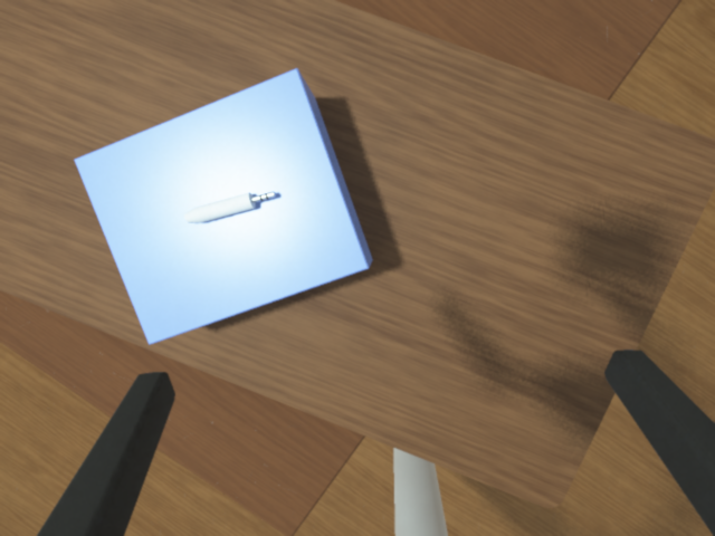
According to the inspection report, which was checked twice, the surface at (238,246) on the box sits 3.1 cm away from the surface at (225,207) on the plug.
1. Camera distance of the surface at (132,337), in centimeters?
The depth is 40.6 cm.
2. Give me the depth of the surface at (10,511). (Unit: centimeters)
171.5 cm from the camera.
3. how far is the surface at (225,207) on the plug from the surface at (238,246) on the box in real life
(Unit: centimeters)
3.1 cm, as you mentioned.
